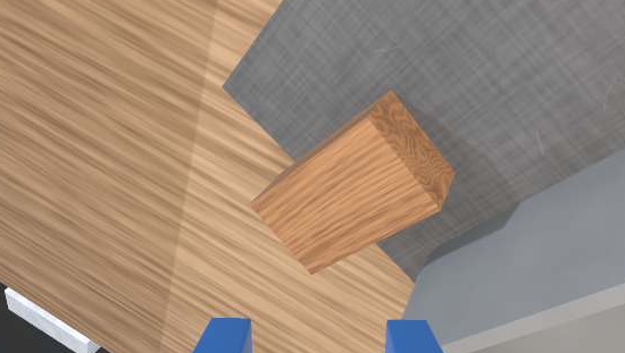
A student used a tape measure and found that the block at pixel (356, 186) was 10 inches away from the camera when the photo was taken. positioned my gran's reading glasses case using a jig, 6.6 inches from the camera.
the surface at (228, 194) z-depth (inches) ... 14.3
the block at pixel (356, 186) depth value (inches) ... 10
